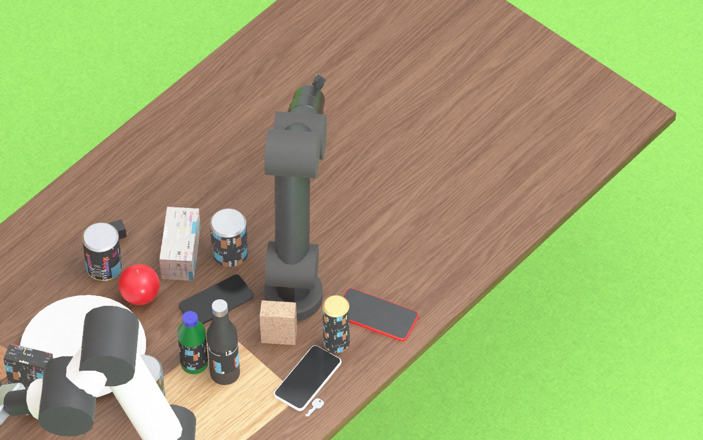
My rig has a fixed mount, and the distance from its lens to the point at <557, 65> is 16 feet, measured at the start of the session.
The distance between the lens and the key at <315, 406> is 15 feet.
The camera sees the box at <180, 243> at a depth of 15 feet.
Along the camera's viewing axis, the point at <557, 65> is 16 feet out.
